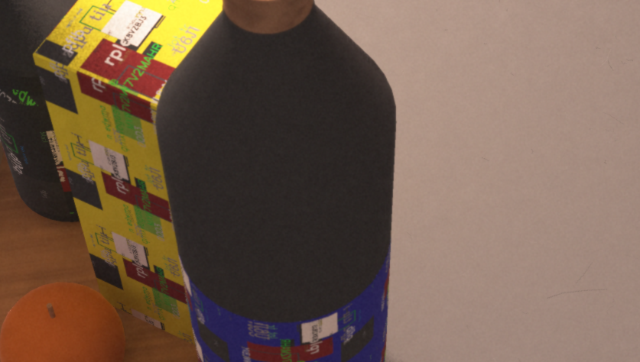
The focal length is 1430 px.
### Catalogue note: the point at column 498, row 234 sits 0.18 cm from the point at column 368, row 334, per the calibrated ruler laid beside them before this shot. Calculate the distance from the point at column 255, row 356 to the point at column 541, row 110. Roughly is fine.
0.29 metres

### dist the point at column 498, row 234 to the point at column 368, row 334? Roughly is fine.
It looks closer to 0.18 metres, so I'd double-check that 0.18 cm.

